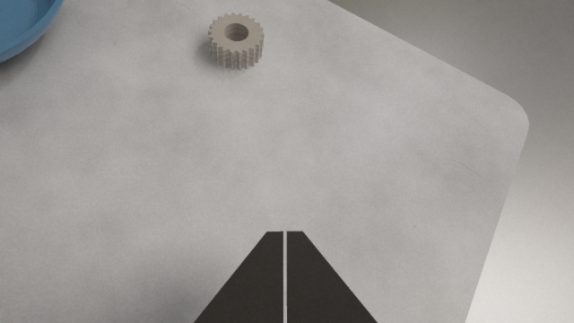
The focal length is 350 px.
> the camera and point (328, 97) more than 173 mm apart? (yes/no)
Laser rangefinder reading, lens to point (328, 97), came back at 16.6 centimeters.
No
